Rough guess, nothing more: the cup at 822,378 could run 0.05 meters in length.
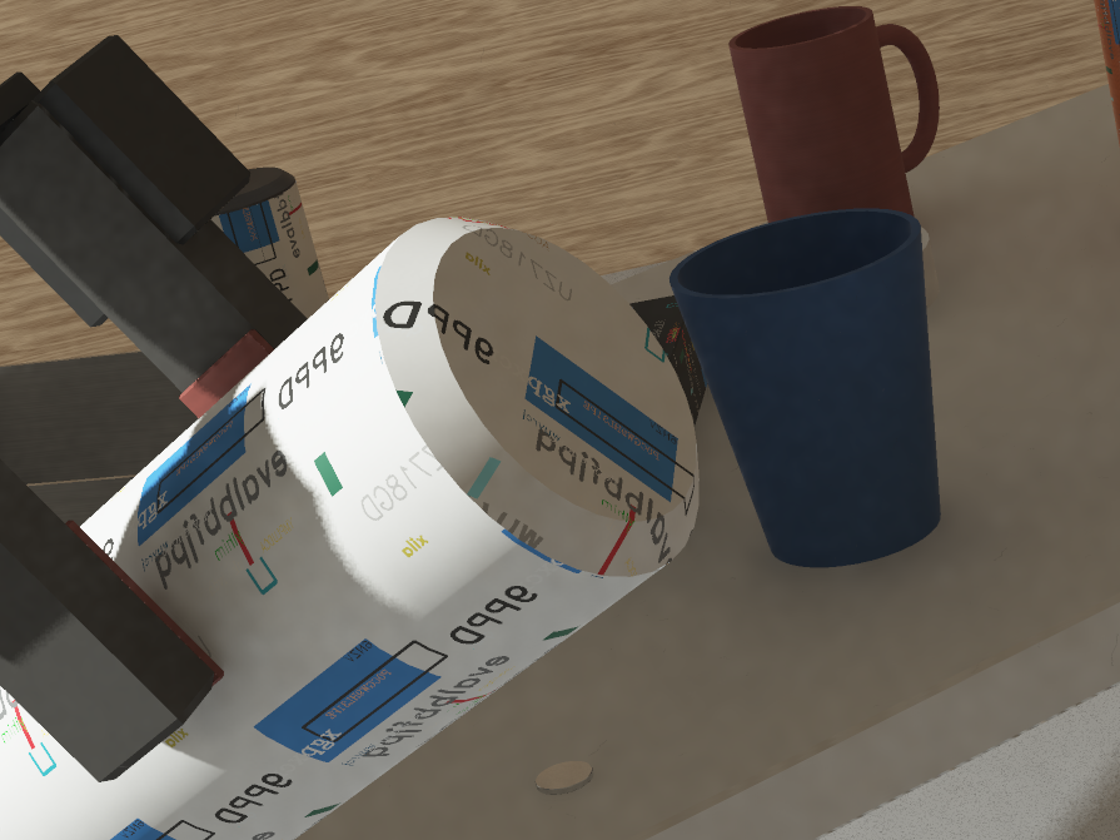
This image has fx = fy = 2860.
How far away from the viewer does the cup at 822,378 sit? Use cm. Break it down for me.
Physical span: about 12.8 cm
Opposite edges: (791, 218), (826, 566)
Apparent span = sqrt((826 - 791)^2 + (566 - 218)^2) = 350 px
Distance = focal length * physical span / apparent span = 2860 * 12.8 / 350 = 104.6 cm
